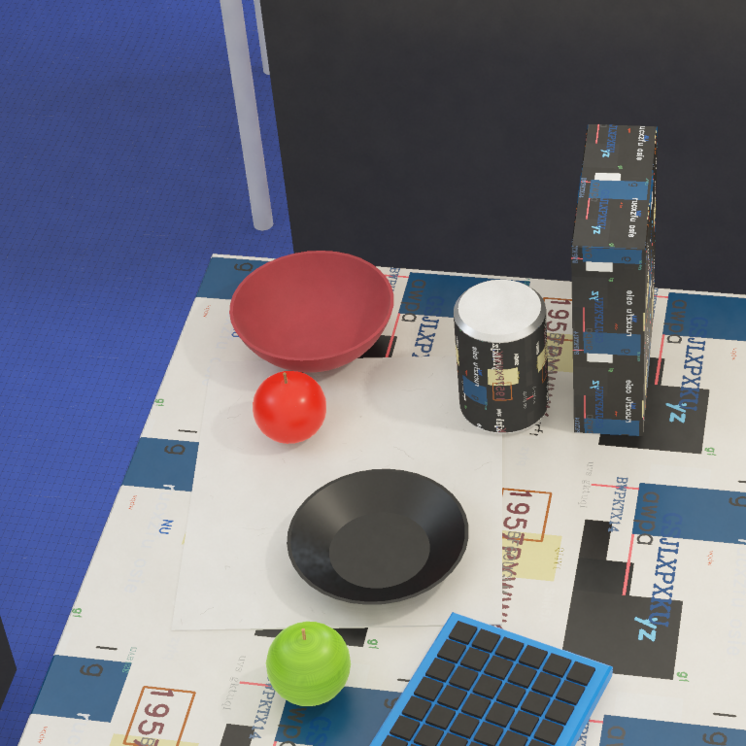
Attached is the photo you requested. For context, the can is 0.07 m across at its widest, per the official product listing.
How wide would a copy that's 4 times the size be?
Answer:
0.28 m.
